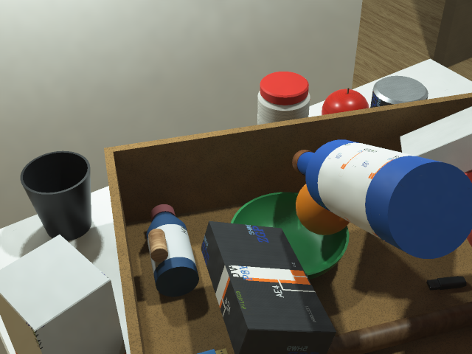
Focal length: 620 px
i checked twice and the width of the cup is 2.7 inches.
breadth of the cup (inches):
2.7
